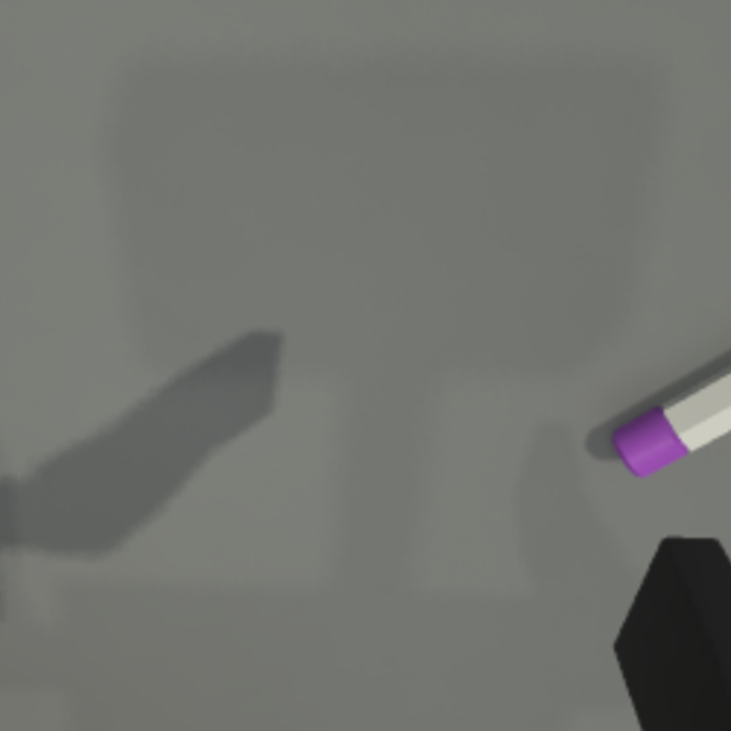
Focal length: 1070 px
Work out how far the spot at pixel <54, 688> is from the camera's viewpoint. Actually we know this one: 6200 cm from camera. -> It looks closer to 24.3 cm, so I'd double-check that 6200 cm.
